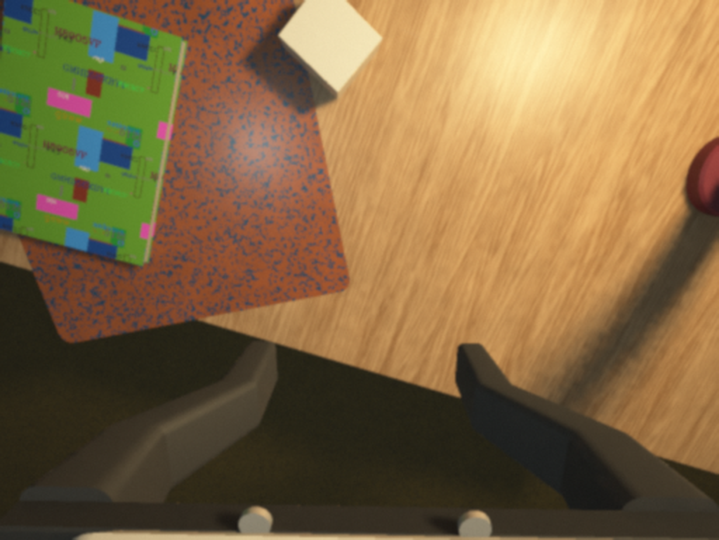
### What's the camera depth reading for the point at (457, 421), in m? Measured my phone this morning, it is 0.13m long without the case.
1.42m

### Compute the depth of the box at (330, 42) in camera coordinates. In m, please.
0.363m

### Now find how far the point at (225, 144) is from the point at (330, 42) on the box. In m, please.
0.147m

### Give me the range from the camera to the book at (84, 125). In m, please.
0.406m

